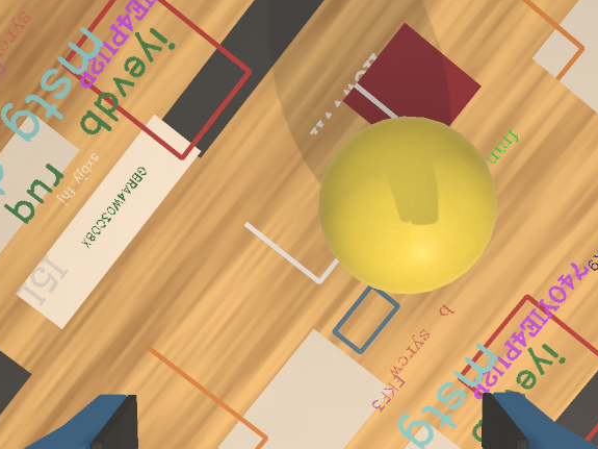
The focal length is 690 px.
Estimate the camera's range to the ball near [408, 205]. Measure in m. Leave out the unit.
0.19
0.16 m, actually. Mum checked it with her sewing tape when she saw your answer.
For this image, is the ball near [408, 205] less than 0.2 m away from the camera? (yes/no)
Yes
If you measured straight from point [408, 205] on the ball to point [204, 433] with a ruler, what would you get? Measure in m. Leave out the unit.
0.1
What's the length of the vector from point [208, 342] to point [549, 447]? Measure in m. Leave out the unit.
0.12
